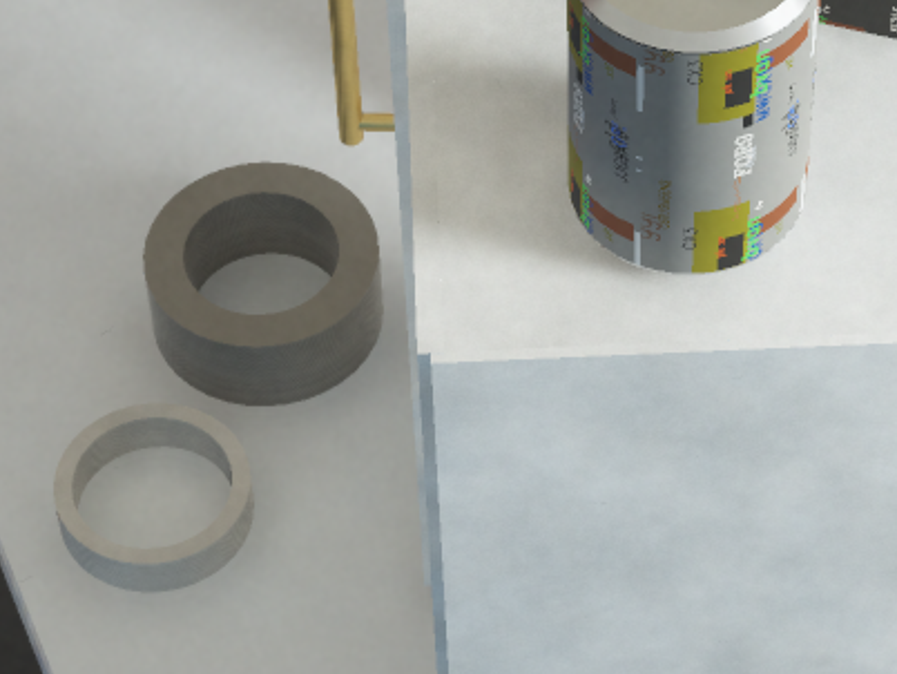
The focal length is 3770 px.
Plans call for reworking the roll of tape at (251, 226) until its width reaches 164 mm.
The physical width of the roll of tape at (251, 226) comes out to 112 mm.
